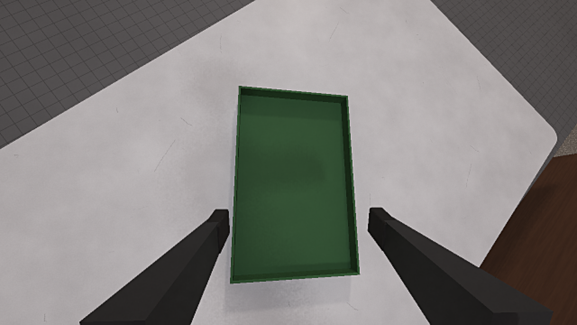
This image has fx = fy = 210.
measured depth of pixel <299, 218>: 21.6 cm
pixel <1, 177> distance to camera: 18.1 cm
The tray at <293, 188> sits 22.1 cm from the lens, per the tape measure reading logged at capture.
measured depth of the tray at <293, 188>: 22.1 cm
